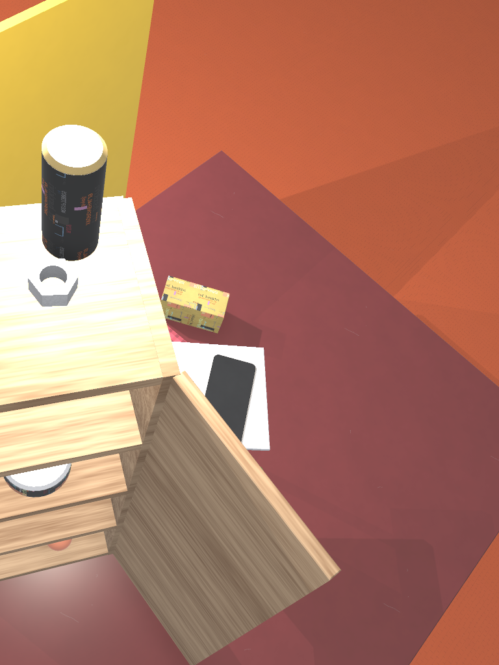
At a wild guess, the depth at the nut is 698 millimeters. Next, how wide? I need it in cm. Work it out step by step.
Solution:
Distance ≈ 69.1 cm
Endpoints: (28, 282), (77, 282)
Apparent size = 77 - 28 = 49 px
Focal length ≈ 770 px
Physical size = distance * apparent size / focal length = 69.1 * 49 / 770 = 4.4 cm
